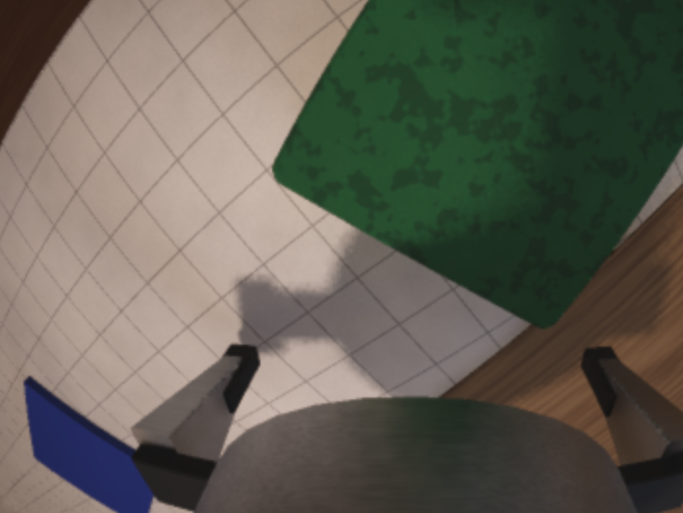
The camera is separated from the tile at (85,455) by 18.5 centimetres.
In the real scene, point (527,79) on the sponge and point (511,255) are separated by 3.3 centimetres, point to point.
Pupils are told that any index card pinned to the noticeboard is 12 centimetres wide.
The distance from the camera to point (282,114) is 10.9 centimetres.
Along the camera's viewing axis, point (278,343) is 13.9 centimetres out.
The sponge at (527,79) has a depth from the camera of 6.1 centimetres.
